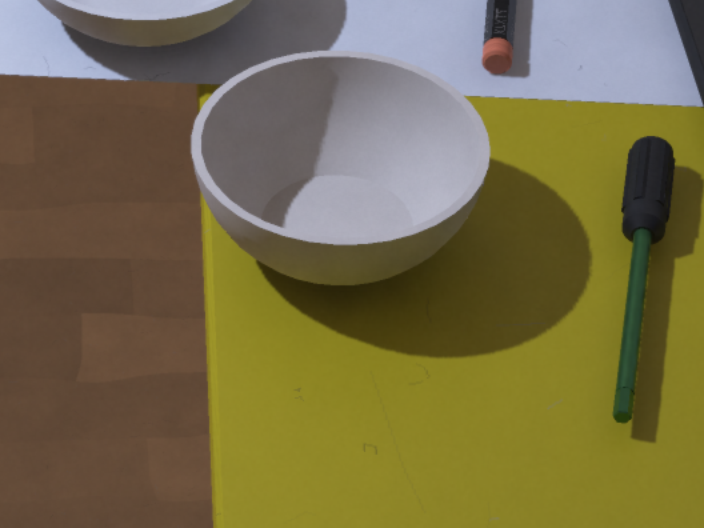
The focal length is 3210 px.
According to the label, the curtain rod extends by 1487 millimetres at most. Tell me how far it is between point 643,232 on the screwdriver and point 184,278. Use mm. Somewhere around 1306 millimetres.
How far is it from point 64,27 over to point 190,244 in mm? Looks like 1238 millimetres.
